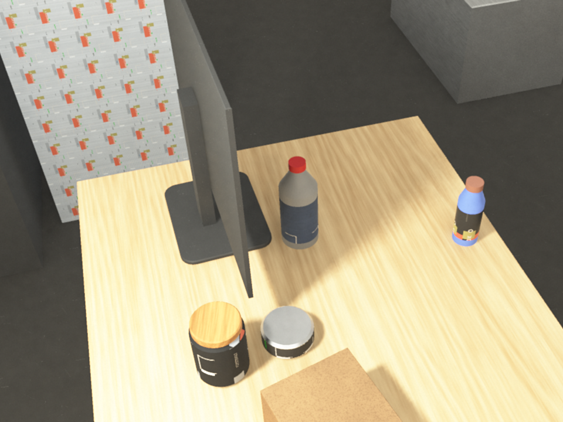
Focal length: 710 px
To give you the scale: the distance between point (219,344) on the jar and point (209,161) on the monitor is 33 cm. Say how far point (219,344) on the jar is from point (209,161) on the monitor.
33 cm.
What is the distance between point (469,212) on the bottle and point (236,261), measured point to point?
Approximately 41.1 cm.
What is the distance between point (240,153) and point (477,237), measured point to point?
Approximately 52.1 cm.
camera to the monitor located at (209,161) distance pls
Approximately 118.9 cm.
